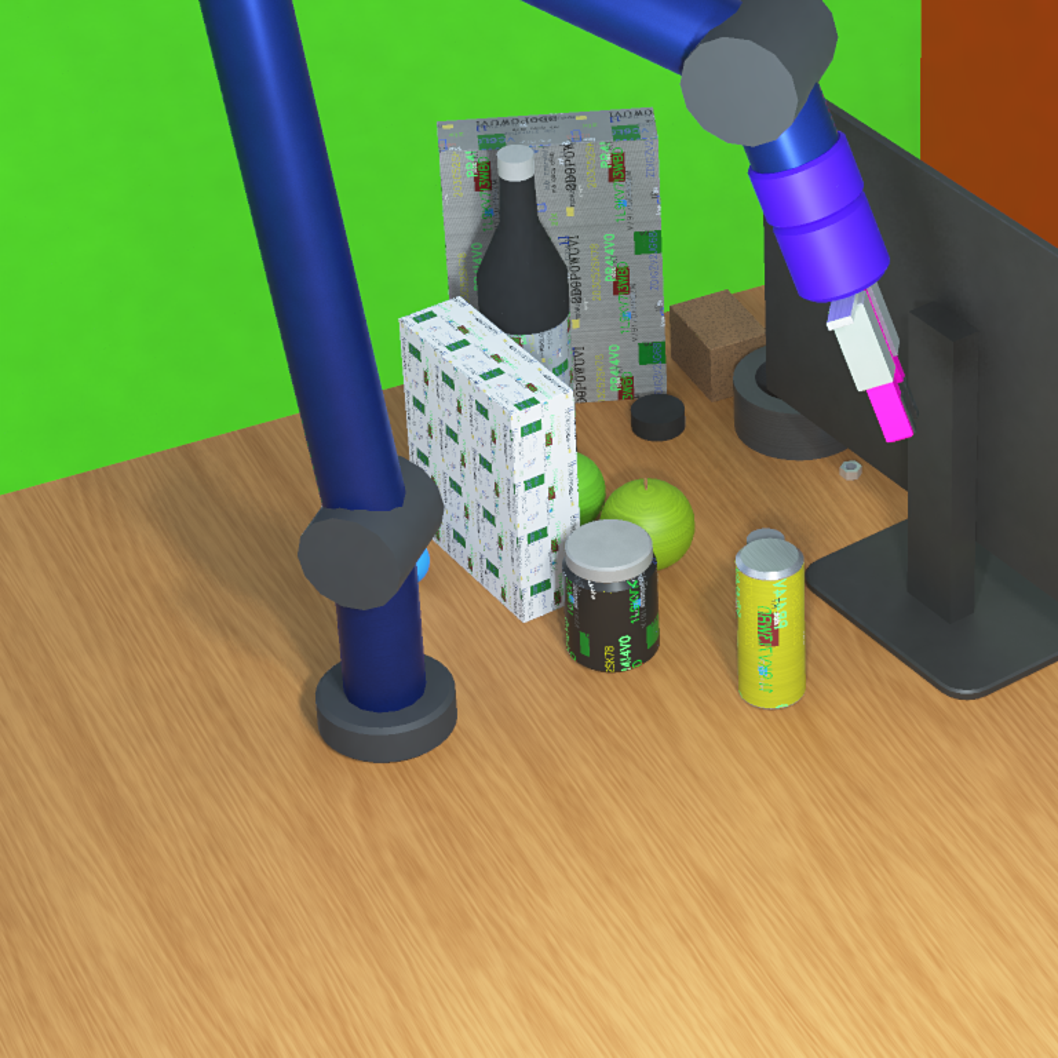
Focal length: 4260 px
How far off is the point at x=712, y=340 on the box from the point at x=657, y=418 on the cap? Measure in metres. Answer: 0.09 m
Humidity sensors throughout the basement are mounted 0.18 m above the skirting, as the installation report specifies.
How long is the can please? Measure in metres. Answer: 0.14 m
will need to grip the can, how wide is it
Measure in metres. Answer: 0.05 m
